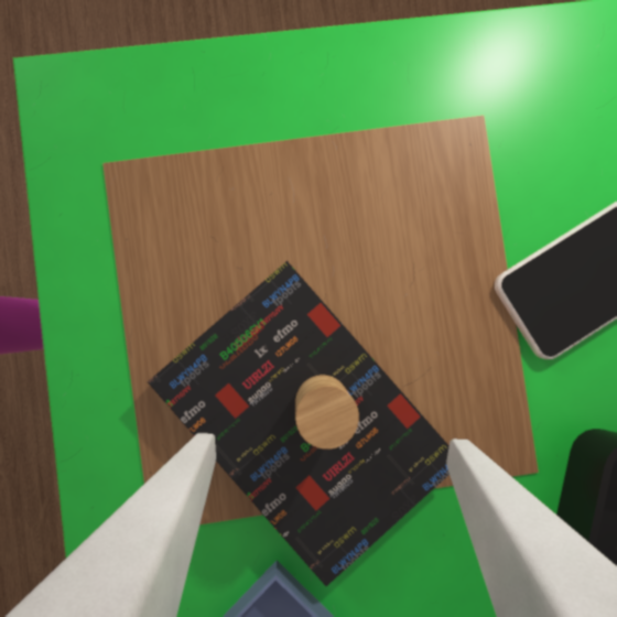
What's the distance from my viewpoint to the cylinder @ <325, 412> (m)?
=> 0.258 m
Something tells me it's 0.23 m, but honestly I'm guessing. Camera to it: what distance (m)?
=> 0.258 m
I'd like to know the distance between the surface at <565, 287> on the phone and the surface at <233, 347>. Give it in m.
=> 0.249 m
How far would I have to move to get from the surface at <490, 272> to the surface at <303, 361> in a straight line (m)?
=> 0.159 m
